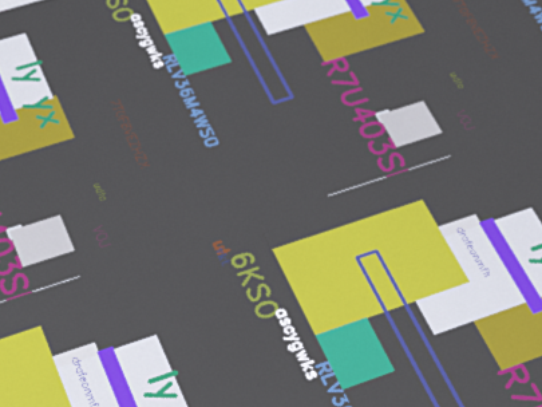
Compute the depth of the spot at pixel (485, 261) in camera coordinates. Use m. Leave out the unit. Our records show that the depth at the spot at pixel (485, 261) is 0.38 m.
0.38
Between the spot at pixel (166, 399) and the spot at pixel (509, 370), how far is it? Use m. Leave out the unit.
0.08
